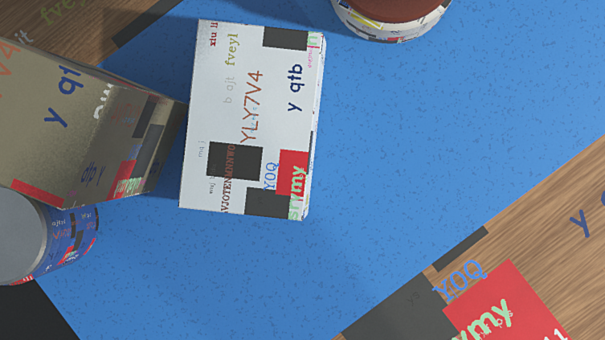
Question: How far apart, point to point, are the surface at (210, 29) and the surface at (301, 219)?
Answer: 13.4 cm

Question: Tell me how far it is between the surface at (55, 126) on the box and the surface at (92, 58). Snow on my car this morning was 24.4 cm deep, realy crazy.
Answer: 22.5 cm

